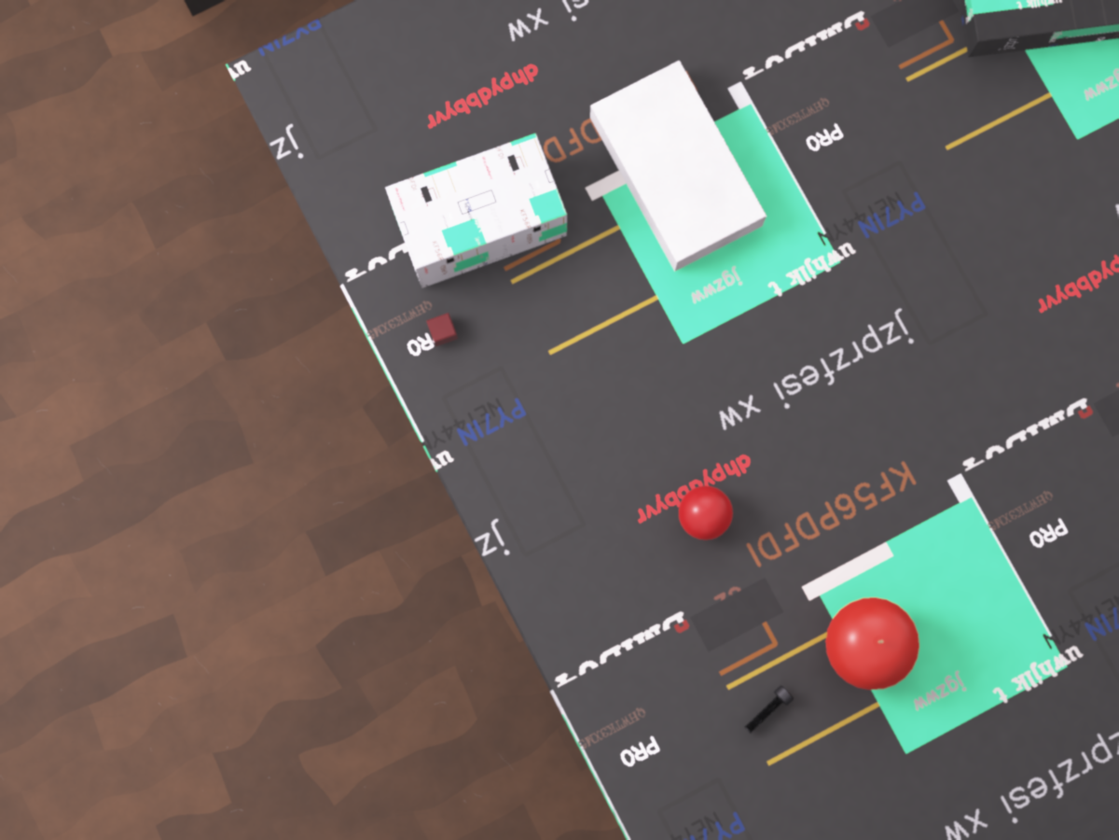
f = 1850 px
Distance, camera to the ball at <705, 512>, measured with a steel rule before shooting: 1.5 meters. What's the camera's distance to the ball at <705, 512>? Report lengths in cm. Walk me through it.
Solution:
Depth ~ 150.0 cm, as given
So the depth is 150.0 cm.
